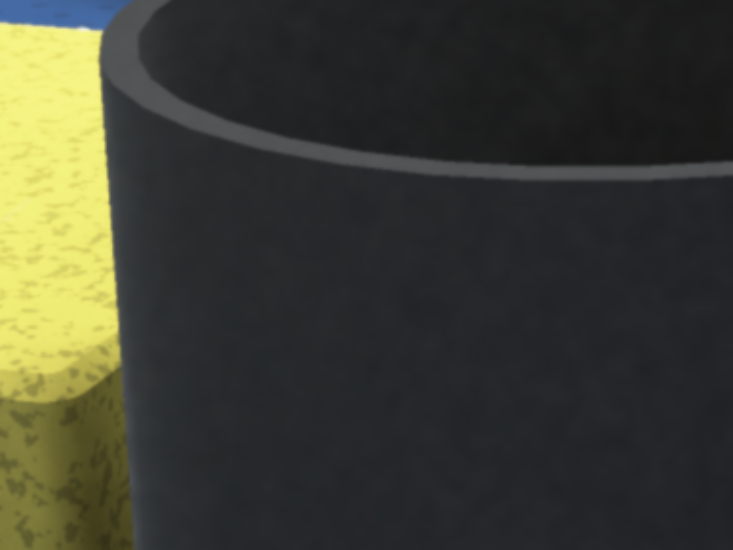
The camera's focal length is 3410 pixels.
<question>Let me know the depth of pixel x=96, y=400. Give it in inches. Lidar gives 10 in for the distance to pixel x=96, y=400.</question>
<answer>No need to estimate: it's 10 in.</answer>
